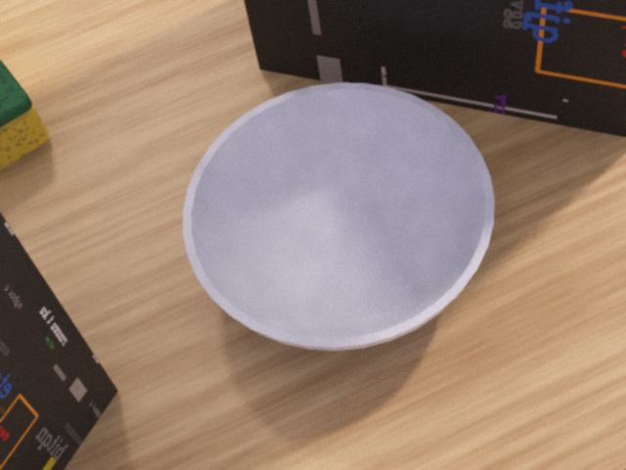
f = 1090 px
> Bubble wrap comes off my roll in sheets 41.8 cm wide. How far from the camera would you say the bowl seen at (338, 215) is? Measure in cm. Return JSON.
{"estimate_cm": 40.1}
